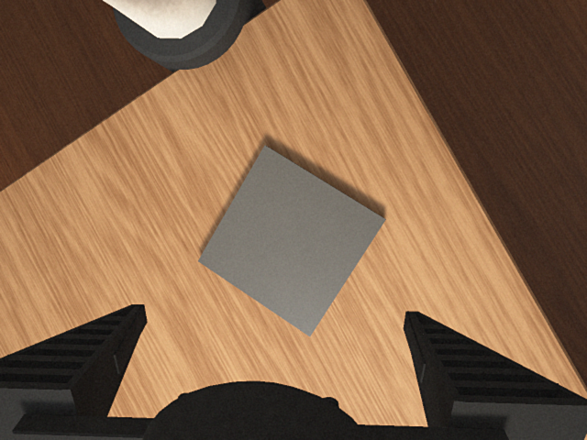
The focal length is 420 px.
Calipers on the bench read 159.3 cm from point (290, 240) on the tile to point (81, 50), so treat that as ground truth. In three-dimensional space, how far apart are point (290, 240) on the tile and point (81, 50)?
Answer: 159.3 cm.
